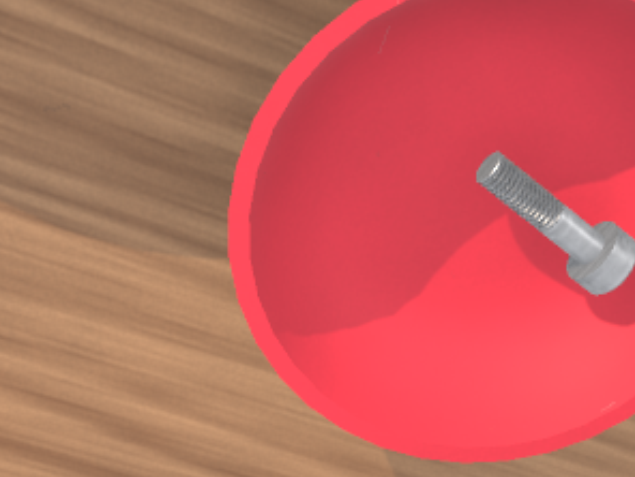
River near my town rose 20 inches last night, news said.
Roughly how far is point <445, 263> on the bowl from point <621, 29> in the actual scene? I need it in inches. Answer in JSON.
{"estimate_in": 1.9}

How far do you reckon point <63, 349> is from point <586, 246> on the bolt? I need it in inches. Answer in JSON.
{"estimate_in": 3.5}

